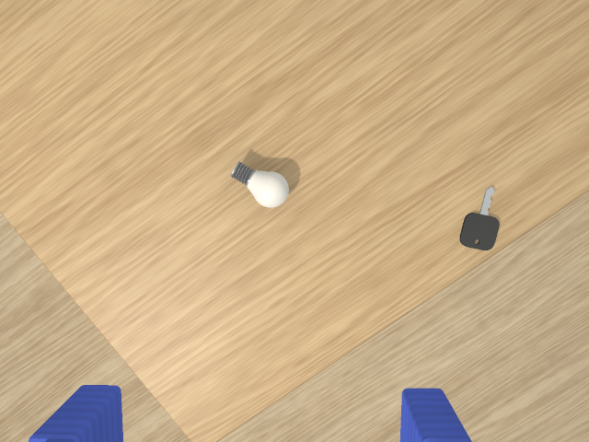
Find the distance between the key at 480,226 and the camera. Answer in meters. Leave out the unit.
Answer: 0.354
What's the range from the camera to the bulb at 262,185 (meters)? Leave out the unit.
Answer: 0.333
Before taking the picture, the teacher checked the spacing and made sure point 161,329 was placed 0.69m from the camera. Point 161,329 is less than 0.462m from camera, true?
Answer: No
